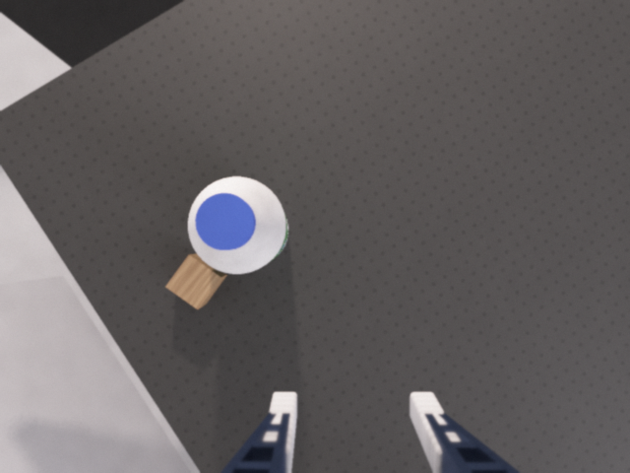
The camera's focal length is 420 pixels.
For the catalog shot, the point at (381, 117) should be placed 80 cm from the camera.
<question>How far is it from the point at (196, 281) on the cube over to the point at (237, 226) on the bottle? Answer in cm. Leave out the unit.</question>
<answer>13.8</answer>
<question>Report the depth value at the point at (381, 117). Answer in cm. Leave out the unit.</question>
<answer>37.6</answer>
